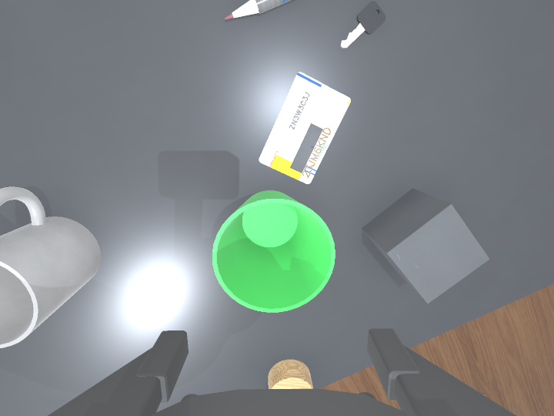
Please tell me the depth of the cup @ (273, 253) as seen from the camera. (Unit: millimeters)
286 millimeters
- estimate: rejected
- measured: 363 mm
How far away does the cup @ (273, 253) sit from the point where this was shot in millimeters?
363 millimeters
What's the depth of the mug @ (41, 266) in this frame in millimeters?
280 millimeters
